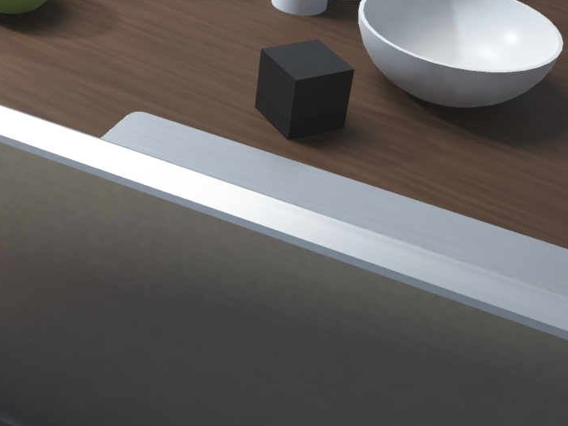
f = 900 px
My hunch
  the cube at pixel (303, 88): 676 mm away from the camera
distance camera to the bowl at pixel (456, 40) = 692 mm
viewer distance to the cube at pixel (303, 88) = 556 mm
